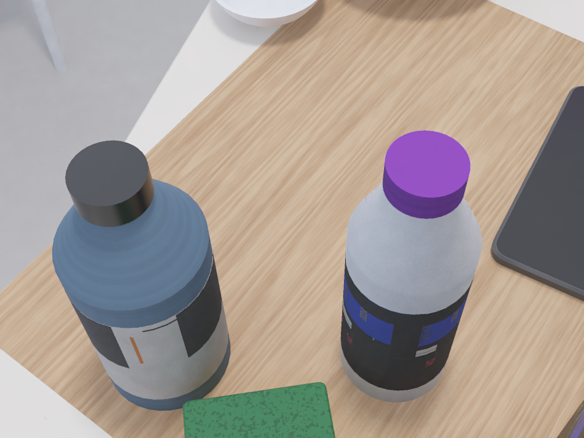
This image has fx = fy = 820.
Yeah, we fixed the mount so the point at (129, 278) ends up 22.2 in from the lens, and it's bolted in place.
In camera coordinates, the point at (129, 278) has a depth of 22.2 in.
